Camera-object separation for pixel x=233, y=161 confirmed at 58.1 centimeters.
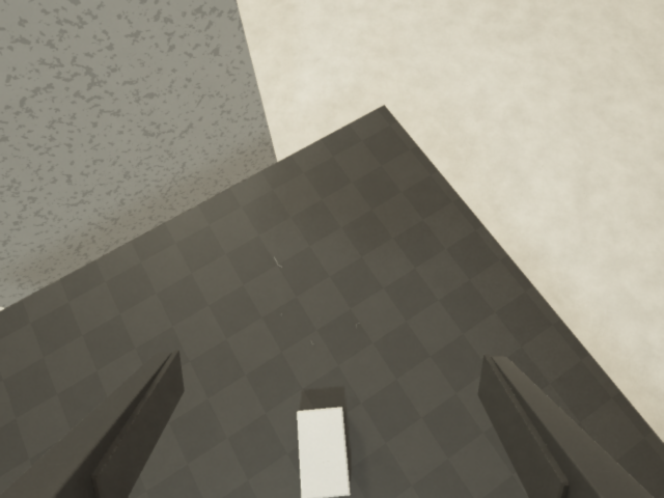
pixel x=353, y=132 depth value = 21 centimeters
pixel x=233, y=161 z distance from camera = 58.1 centimeters
